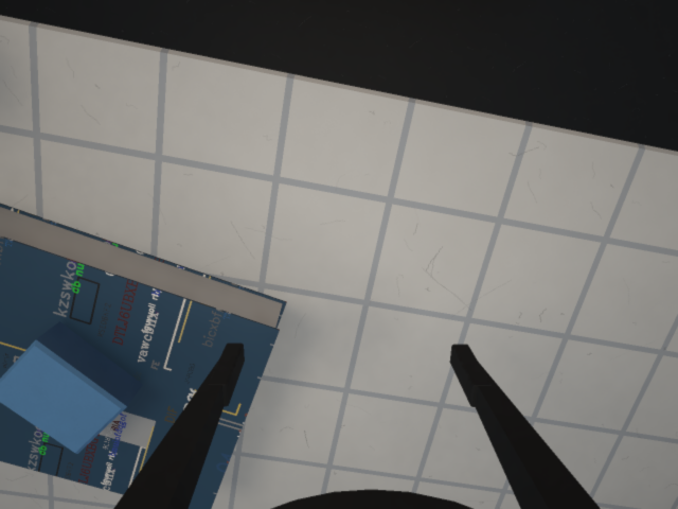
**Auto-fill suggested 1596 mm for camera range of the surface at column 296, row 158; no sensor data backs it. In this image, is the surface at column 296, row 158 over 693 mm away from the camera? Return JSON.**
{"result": false}

